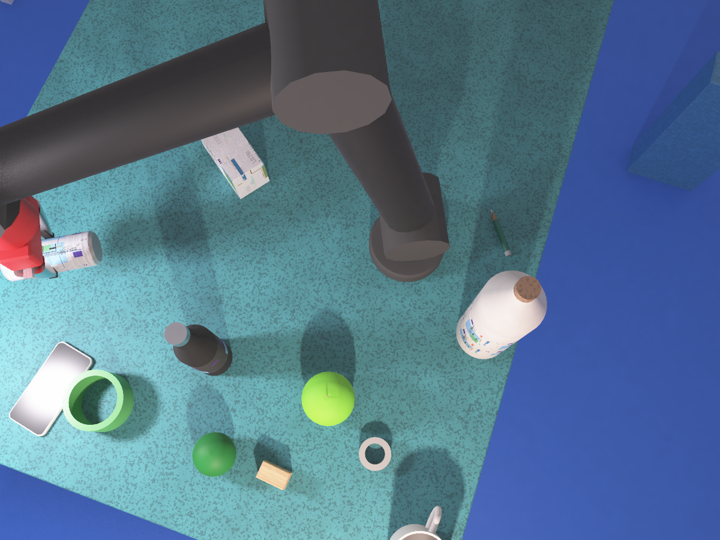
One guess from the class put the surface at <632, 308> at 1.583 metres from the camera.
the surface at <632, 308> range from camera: 2.002 metres.
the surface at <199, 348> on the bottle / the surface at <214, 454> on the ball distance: 0.177 metres.
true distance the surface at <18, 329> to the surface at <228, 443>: 0.423 metres.
